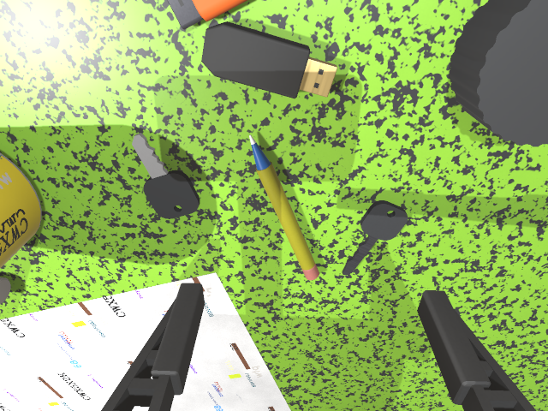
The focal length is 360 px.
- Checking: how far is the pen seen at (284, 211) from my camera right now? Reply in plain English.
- The distance between the lens and the pen seen at (284, 211) is 6.8 in.
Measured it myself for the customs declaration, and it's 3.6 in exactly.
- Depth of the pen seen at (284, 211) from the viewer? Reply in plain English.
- The distance from the camera to the pen seen at (284, 211) is 3.6 in.
